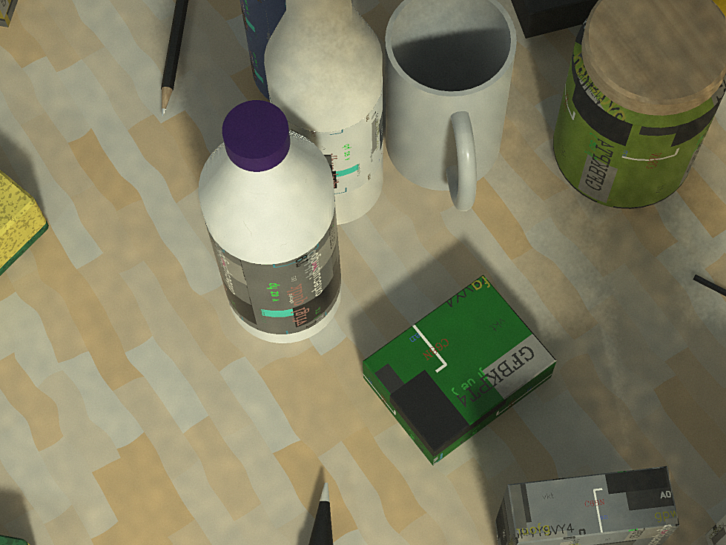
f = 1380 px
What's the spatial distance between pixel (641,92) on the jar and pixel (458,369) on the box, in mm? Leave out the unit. 176
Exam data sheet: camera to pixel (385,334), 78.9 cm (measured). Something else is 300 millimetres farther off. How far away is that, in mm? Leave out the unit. 1089
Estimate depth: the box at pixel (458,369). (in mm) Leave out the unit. 748
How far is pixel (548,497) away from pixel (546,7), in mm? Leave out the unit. 321
